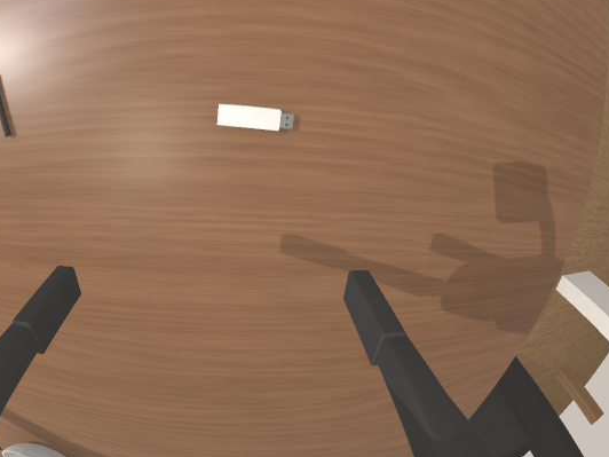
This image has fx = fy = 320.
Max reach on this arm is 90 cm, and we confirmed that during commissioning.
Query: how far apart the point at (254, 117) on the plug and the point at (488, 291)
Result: 23.7 cm
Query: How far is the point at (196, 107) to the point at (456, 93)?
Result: 15.2 cm
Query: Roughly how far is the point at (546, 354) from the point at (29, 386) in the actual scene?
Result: 262.5 cm
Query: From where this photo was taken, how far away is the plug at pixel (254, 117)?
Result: 14.9 cm
